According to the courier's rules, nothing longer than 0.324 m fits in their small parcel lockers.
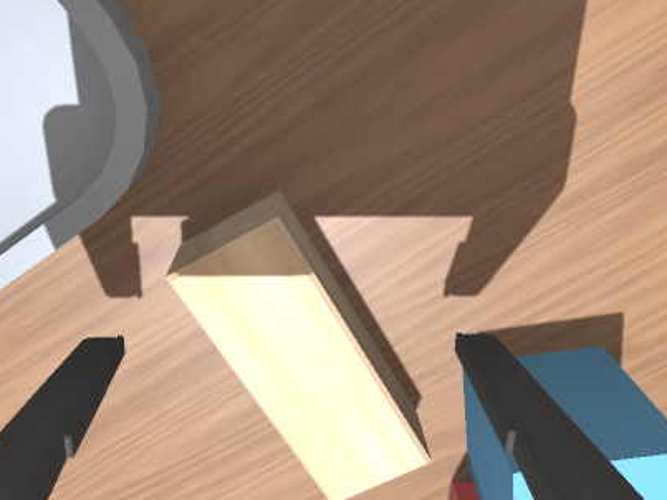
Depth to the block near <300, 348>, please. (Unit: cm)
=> 11.4
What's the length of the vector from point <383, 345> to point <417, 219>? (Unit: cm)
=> 3.2
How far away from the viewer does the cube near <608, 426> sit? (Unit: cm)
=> 11.7
